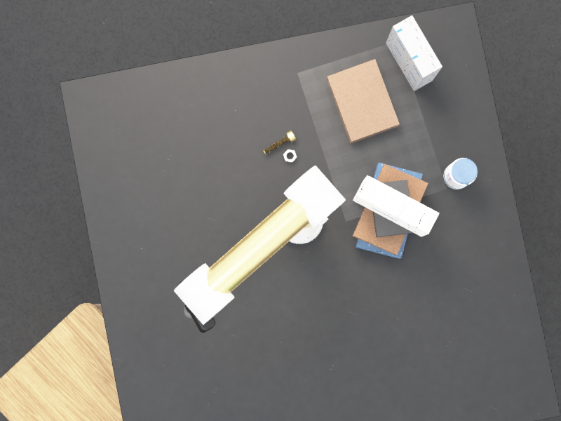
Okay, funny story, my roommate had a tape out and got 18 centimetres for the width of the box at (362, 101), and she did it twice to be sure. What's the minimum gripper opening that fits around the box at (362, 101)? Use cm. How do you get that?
Physical size ≈ 18.0 cm (from the question)
So the width is 18.0 cm.
